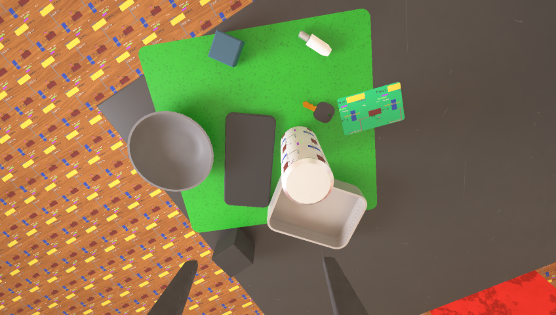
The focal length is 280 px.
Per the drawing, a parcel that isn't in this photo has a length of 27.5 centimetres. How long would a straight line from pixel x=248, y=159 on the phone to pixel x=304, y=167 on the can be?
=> Around 14.8 centimetres, point to point.
